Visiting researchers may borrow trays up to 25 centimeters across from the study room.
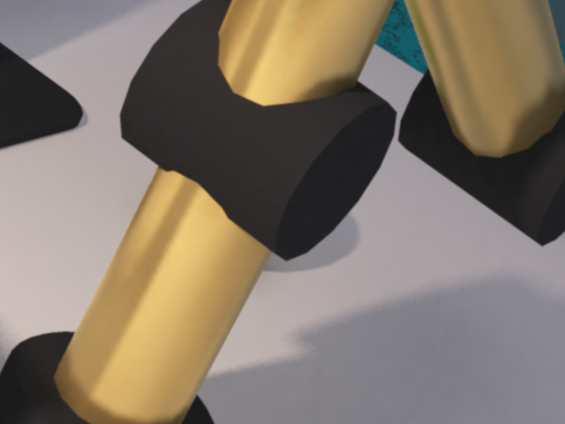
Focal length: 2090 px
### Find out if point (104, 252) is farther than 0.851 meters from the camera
yes

